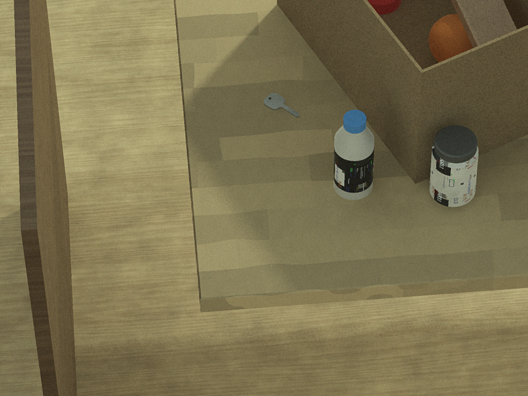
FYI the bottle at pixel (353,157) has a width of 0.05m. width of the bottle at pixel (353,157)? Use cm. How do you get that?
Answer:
True size: about 5.0 cm, as given
There's nothing to calculate: the width is 5.0 cm.
